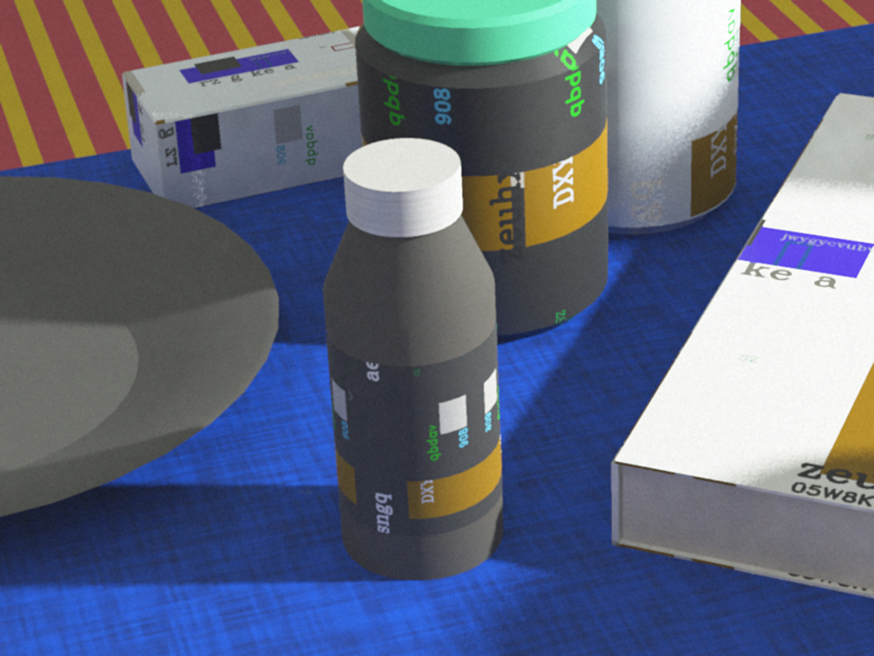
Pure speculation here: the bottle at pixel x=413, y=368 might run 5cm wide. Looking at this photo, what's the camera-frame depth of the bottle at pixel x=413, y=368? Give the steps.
Real size: about 4.5 cm
Opposite edges: (328, 363), (497, 355)
Size in the image = sqrt((497 - 328)^2 + (363 - 355)^2) = 169 px
Focal length: about 2410 px
Distance from the camera = focal length * real size / size in the image = 2410 * 4.5 / 169 = 64.2 cm
